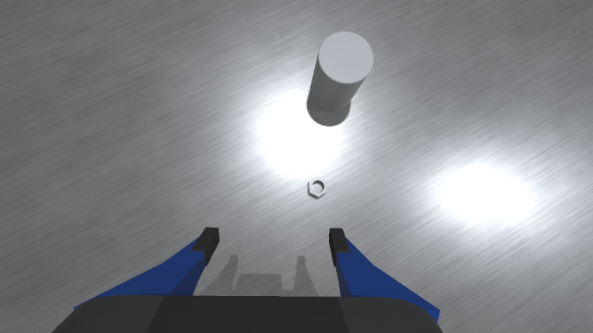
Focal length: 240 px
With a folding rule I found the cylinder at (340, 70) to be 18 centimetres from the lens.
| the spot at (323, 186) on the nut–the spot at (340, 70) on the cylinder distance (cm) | 9.8 |
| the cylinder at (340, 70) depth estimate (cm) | 18 |
